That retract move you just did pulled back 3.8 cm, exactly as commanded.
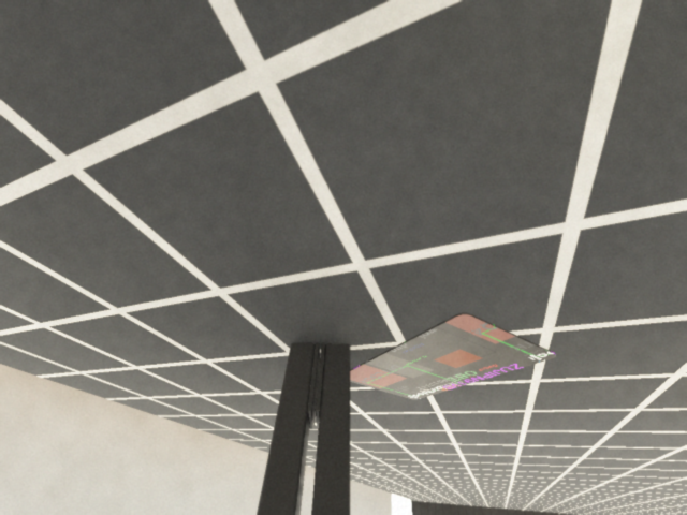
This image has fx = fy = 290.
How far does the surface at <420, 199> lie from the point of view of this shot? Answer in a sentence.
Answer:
In camera coordinates, the surface at <420, 199> has a depth of 6.6 cm.
